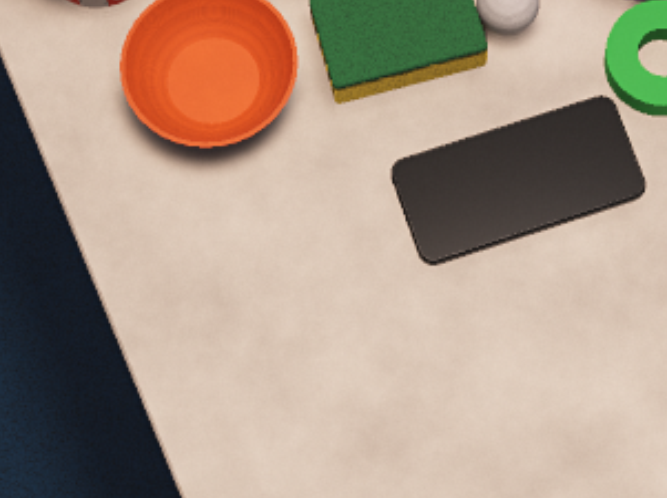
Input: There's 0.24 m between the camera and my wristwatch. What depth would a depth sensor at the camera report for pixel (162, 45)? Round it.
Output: 1.4 m
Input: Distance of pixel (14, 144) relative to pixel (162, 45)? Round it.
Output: 0.9 m
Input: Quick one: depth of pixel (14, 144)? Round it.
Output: 2.3 m
